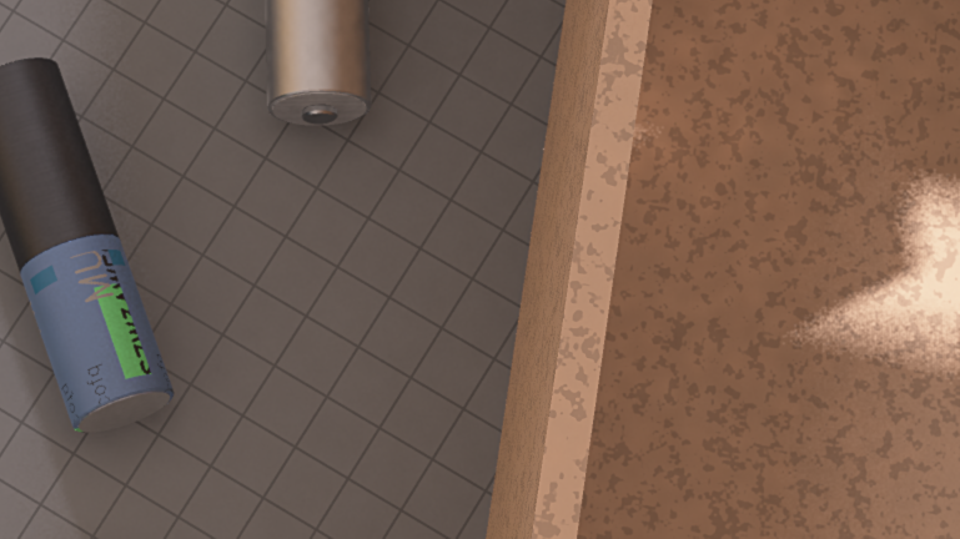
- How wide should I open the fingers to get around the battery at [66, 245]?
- 14 mm
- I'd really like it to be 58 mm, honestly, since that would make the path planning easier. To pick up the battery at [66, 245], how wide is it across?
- 14 mm
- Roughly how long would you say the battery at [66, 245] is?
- 52 mm
